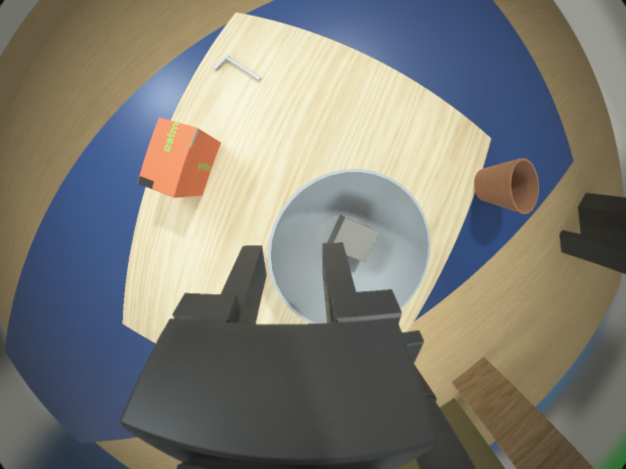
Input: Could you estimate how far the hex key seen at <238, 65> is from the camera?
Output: 9.6 inches
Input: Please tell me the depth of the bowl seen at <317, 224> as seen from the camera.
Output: 11.3 inches
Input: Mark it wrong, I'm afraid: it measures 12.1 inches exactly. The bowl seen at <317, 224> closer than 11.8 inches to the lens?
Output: no
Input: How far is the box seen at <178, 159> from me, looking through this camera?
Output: 8.2 inches
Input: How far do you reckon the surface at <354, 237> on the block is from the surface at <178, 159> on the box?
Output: 8.3 inches
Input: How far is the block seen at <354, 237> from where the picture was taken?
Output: 10.9 inches
